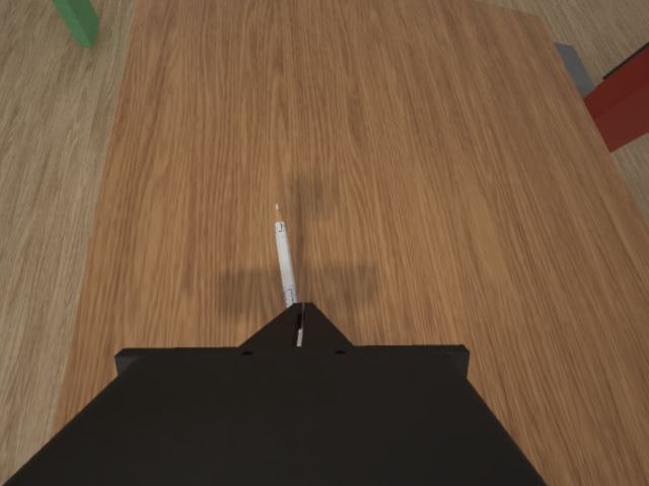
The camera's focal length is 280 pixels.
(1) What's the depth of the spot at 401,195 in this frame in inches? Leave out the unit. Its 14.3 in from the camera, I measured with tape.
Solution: 14.3
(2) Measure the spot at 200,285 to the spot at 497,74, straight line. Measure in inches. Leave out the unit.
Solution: 24
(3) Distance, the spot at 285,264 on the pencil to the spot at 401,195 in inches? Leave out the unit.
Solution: 7.2
